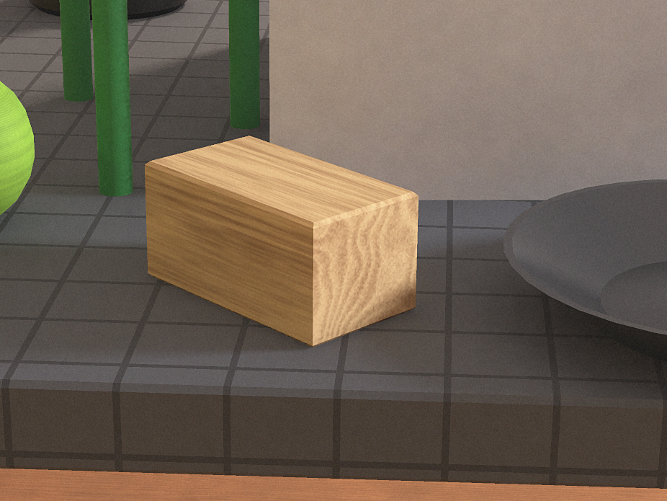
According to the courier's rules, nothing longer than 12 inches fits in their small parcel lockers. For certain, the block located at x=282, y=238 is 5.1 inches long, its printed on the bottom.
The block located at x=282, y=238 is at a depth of 28.7 inches.
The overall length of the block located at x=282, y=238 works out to 5.1 inches.
